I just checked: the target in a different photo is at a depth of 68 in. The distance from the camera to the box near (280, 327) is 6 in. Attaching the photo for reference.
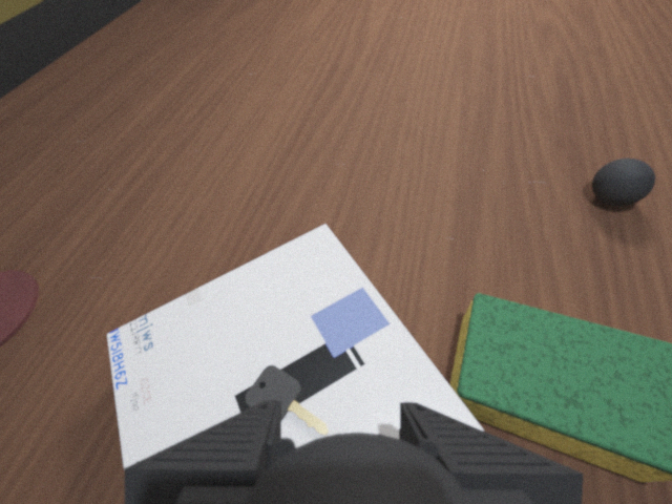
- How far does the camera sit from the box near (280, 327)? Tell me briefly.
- The depth of the box near (280, 327) is 6 in.
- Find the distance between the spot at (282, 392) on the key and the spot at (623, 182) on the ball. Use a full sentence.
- The spot at (282, 392) on the key and the spot at (623, 182) on the ball are 8.4 in apart.
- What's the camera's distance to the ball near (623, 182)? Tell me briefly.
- The ball near (623, 182) sits 7.7 in from the camera.
